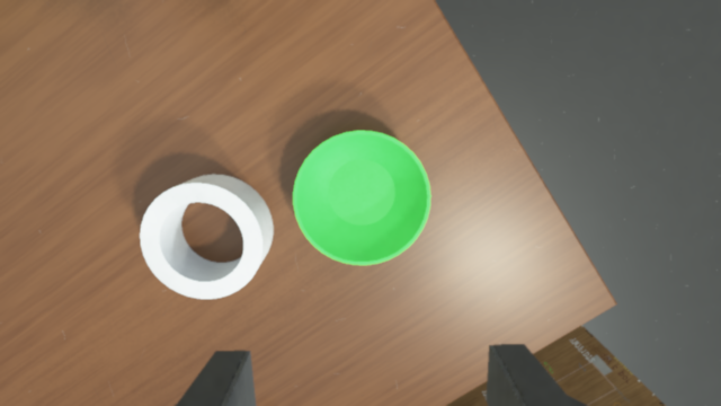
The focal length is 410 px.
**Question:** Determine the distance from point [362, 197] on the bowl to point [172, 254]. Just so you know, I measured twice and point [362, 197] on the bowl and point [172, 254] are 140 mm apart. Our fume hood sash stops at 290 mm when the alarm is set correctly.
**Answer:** 140 mm

